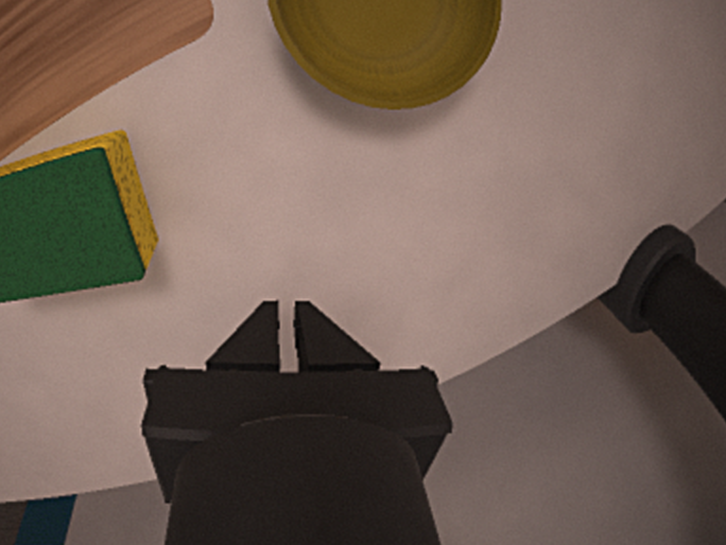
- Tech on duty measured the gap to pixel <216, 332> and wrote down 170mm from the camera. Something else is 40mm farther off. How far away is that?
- It works out to 210mm.
